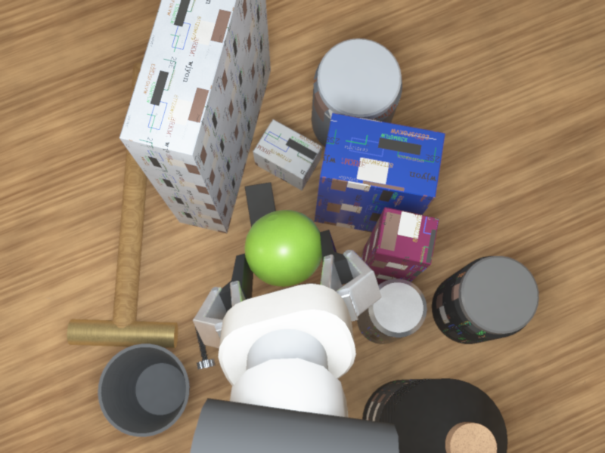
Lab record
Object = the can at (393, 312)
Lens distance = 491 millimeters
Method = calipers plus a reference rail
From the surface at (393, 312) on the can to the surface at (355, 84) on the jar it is 161 millimeters.
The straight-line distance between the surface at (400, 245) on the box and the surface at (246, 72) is 157 millimeters.
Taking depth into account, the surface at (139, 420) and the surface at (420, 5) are 404 millimeters apart.
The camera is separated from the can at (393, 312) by 491 millimeters.
